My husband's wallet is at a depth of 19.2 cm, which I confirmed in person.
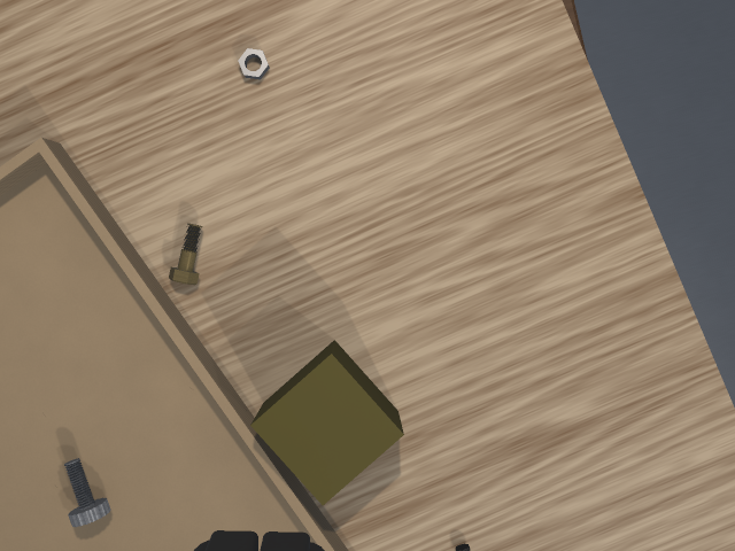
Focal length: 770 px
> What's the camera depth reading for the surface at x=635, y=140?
Approx. 102.7 cm
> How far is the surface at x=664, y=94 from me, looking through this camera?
Approx. 102.4 cm
